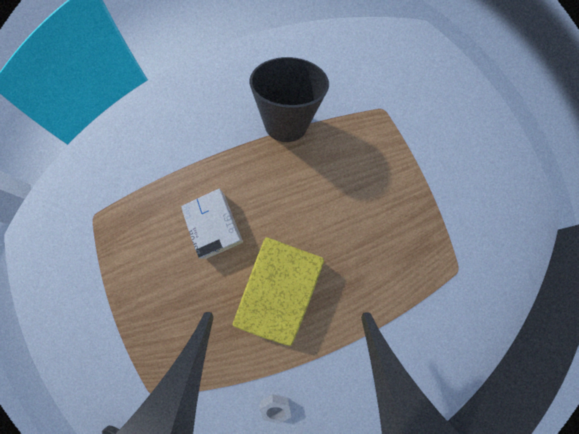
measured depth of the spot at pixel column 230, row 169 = 278 mm.
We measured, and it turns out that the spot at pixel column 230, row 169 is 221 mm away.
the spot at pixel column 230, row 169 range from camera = 221 mm.
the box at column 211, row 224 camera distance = 187 mm.
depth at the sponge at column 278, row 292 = 173 mm.
